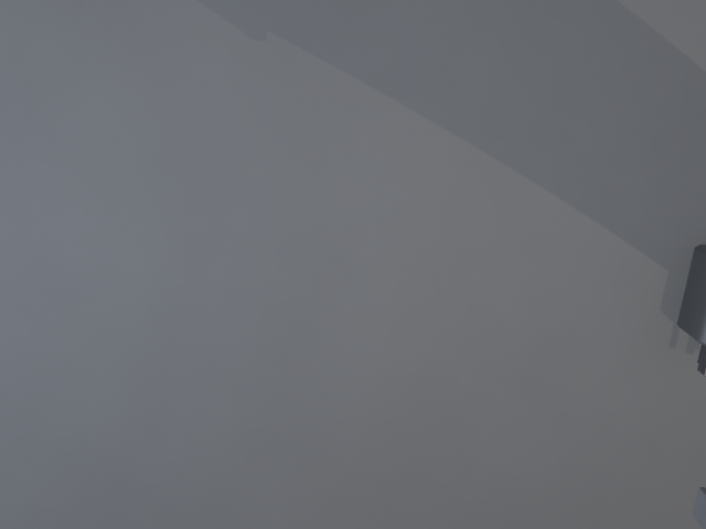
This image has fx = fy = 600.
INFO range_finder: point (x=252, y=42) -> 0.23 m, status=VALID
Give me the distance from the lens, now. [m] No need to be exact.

0.23 m

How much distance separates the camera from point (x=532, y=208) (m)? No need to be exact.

~0.25 m

